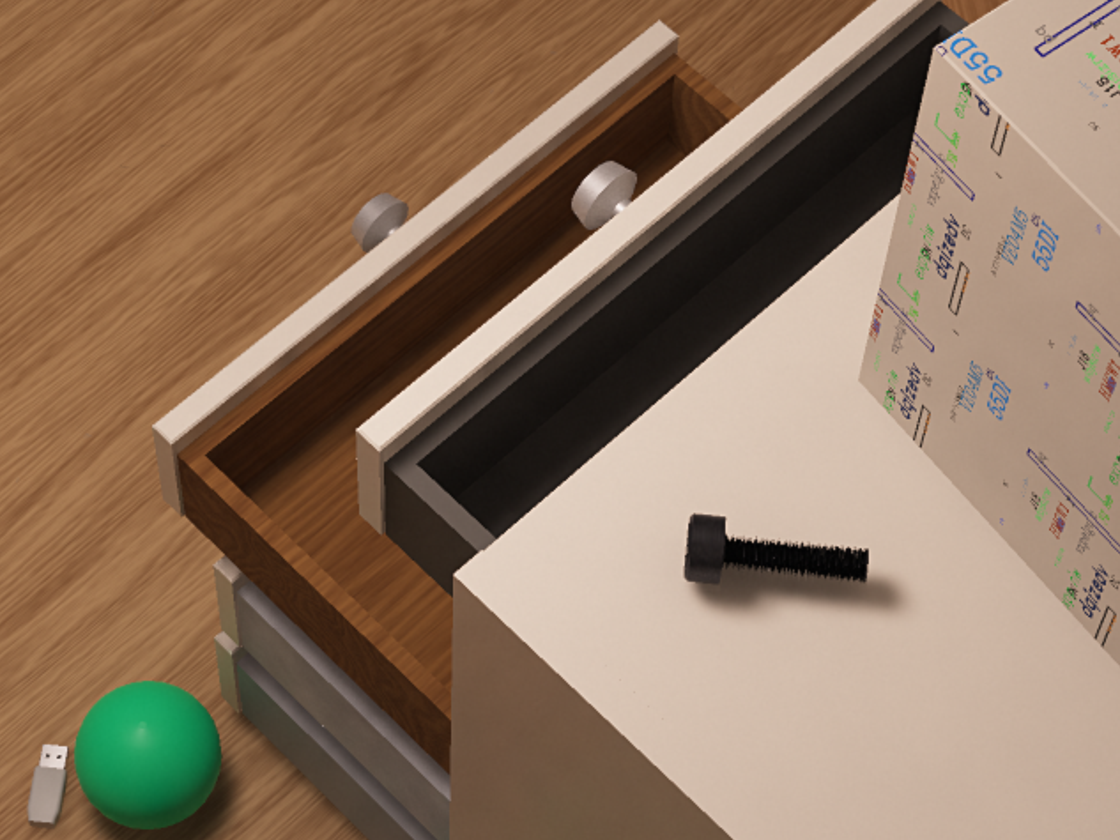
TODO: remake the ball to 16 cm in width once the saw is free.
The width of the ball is 6 cm.
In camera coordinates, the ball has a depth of 146 cm.
